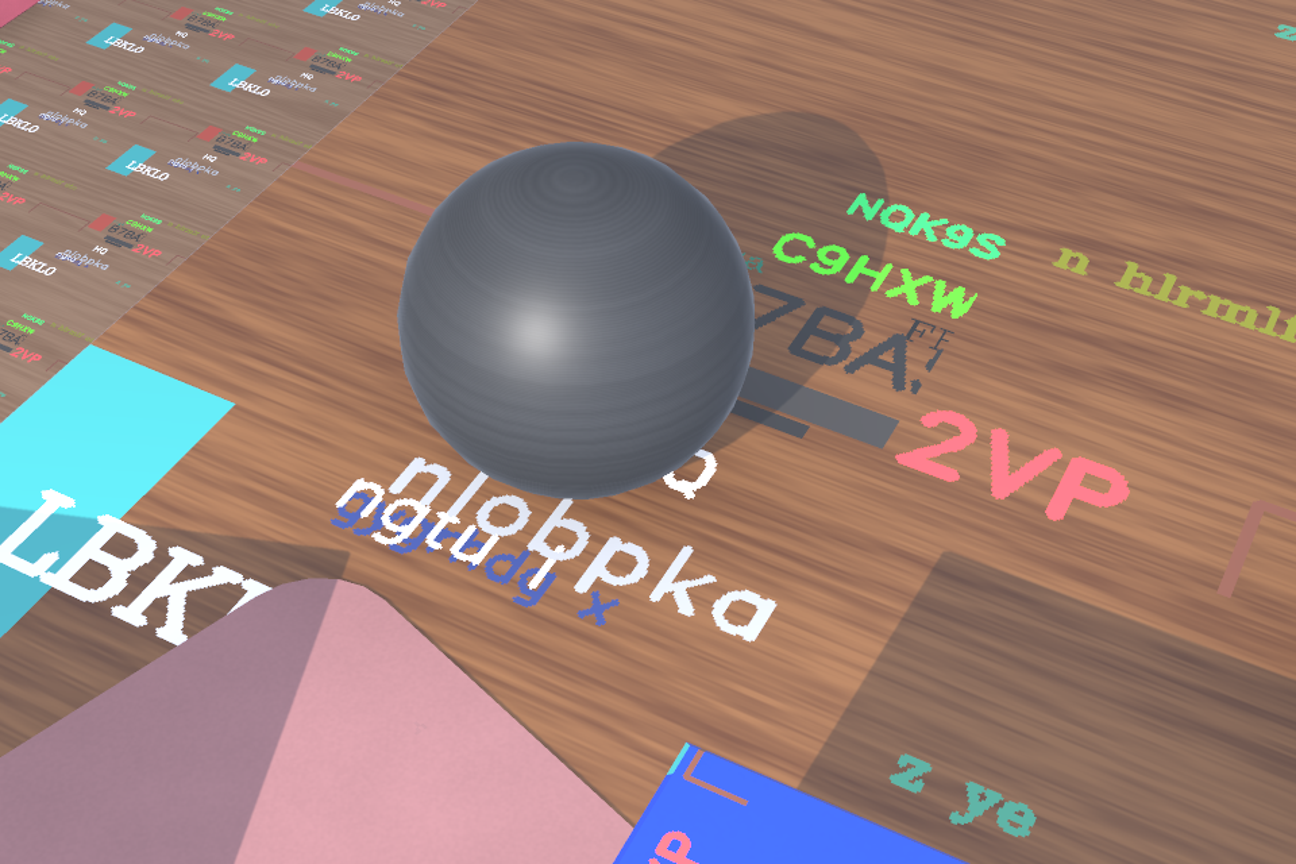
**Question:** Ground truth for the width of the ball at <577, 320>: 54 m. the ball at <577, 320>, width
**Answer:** It looks closer to 54 millimeters, so I'd double-check that 54 m.

